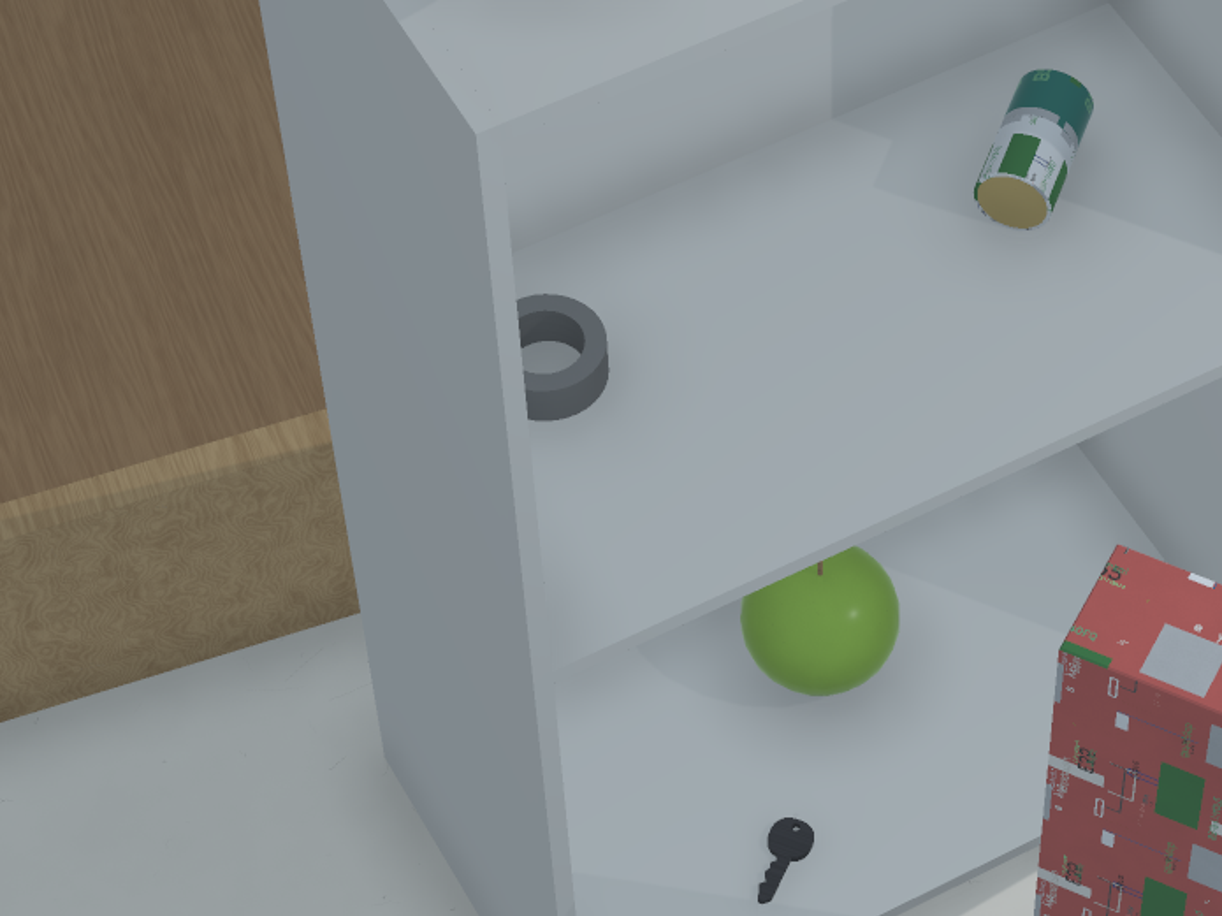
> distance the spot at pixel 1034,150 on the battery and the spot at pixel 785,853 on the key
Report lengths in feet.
About 1.2 feet
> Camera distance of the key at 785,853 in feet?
About 5.7 feet
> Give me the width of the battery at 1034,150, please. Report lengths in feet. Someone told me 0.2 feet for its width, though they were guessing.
About 0.1 feet
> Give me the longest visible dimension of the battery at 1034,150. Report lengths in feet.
About 0.2 feet
